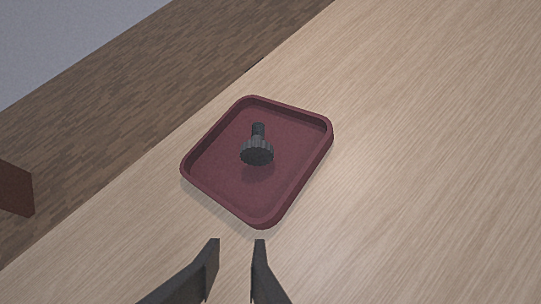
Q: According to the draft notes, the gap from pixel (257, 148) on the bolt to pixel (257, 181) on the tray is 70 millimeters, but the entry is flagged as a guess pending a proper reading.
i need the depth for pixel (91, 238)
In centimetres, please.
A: 36.8 cm
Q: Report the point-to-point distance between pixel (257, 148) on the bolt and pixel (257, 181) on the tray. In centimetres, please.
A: 5.1 cm
